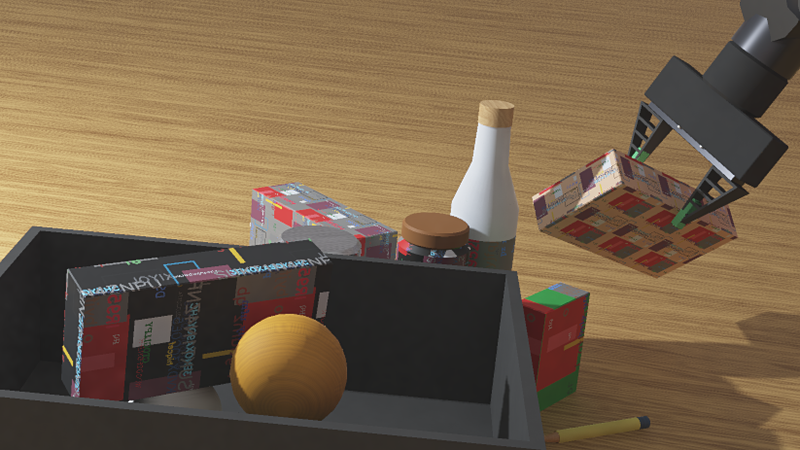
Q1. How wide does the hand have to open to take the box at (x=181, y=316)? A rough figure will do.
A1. 10 cm

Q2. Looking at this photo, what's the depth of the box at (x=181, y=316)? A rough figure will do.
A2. 91 cm

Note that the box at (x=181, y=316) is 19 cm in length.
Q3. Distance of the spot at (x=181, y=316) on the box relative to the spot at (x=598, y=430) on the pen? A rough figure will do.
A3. 37 cm

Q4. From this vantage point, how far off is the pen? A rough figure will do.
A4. 107 cm

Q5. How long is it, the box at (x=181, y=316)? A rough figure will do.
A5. 19 cm

